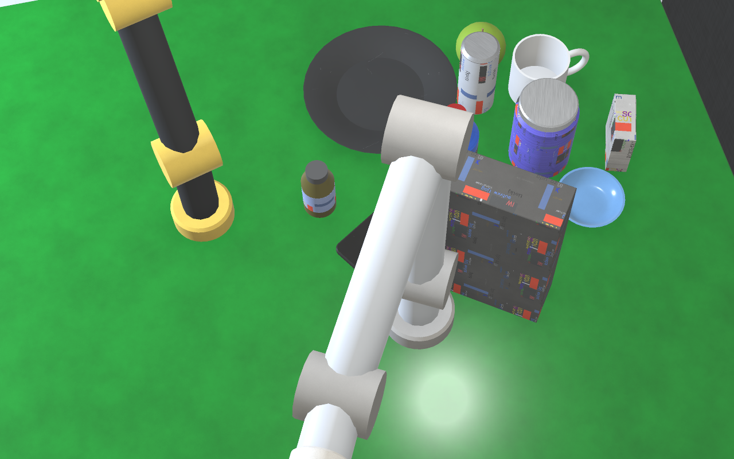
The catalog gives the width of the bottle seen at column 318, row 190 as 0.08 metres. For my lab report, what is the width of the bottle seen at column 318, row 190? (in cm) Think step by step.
Actual span ≈ 8.0 cm (your figure)
Answer: 8.0 cm
